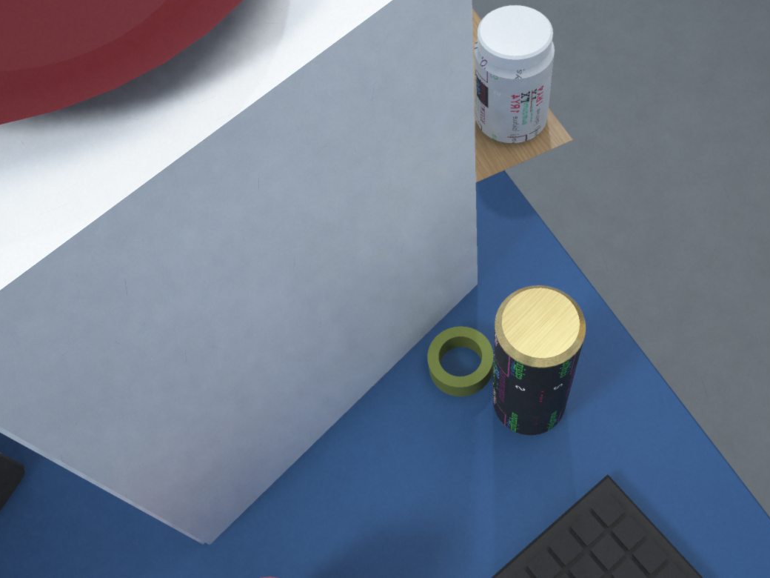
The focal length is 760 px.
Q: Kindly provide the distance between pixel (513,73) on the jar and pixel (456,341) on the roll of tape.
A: Roughly 21.4 cm
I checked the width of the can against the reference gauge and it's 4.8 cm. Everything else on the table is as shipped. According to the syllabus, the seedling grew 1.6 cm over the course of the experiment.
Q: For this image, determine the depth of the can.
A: Roughly 41.1 cm
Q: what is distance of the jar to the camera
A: Roughly 57.2 cm
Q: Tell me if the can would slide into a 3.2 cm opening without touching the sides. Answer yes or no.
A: No
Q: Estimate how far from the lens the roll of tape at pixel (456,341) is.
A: Roughly 54.7 cm
